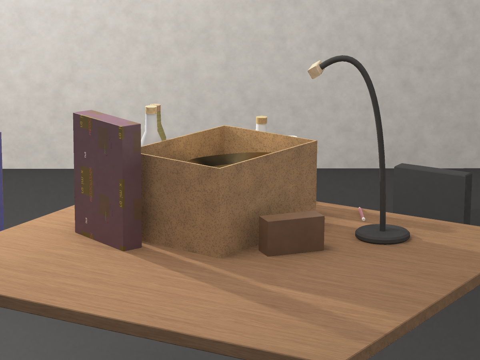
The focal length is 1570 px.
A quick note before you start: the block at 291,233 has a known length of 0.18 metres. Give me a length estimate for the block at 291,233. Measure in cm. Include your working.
Physical size = 18.0 cm (your figure)
So the length is 18.0 cm.
